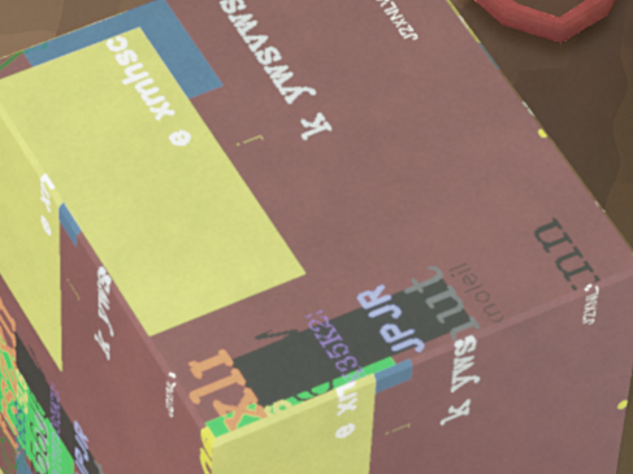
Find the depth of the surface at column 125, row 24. I'd say 25.2 inches.
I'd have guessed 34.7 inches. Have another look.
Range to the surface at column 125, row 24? 25.2 inches or so.
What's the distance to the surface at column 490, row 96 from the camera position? Its depth is about 24.9 inches.
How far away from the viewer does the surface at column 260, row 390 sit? It's roughly 23.5 inches from the lens.
